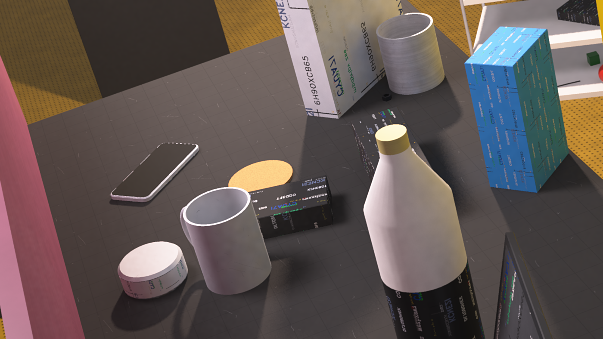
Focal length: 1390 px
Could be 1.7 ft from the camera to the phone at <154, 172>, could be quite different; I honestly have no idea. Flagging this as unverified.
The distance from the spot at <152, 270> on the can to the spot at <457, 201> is 1.3 ft.
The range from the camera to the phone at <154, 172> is 6.6 ft.
